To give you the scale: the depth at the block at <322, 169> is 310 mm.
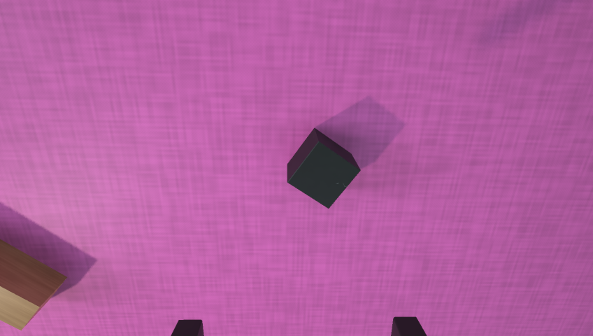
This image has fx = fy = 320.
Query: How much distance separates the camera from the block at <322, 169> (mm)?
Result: 310 mm
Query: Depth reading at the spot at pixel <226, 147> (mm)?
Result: 353 mm
